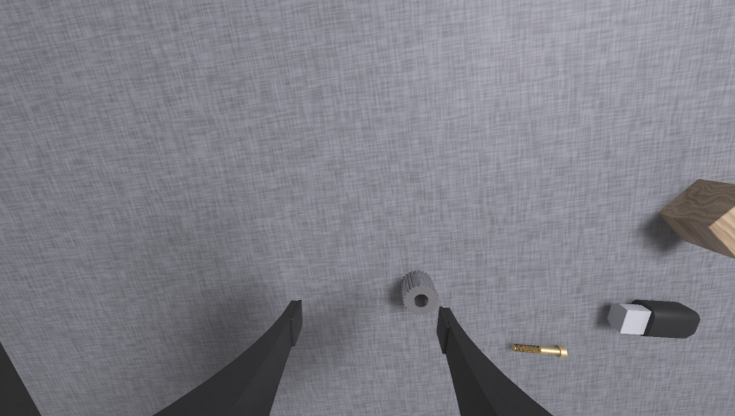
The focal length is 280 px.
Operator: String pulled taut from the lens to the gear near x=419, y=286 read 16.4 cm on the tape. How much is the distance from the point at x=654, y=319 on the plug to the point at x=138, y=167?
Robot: ~32 cm
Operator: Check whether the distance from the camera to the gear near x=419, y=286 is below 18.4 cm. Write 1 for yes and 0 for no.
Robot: 1
